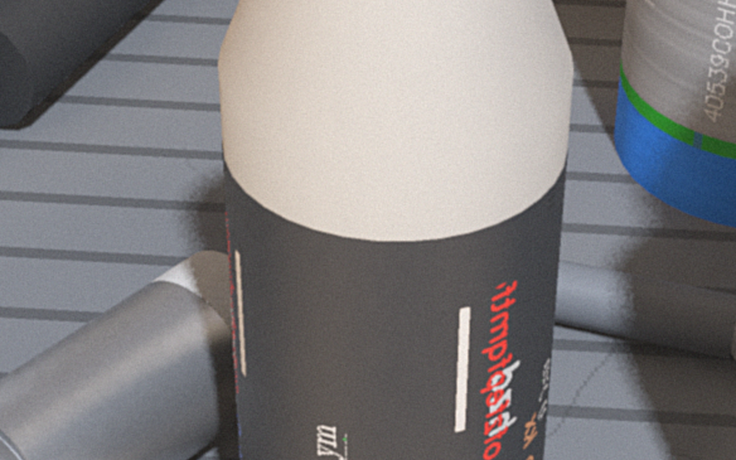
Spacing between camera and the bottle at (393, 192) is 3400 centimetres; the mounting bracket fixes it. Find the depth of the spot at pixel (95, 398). 27 centimetres
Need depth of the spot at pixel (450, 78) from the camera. 21.3 centimetres
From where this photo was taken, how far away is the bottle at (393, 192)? It looks closer to 21.8 centimetres, so I'd double-check that 3400 centimetres.
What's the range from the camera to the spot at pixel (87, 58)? 39.1 centimetres
